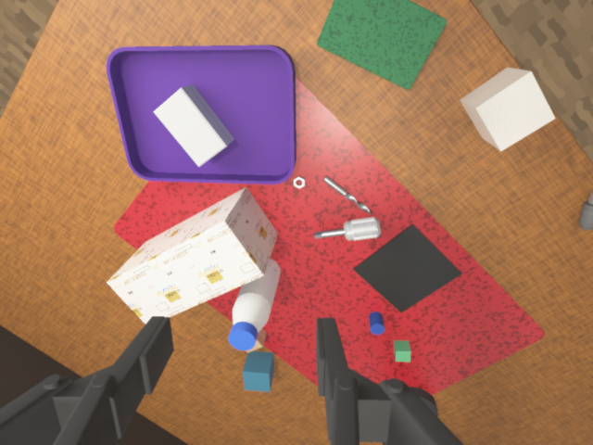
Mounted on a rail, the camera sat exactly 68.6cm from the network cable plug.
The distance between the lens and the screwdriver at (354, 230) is 43.4cm.
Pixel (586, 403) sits 55.5cm from the camera.
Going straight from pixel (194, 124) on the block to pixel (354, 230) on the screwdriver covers 21.9cm.
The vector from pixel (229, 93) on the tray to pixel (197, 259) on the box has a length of 18.7cm.
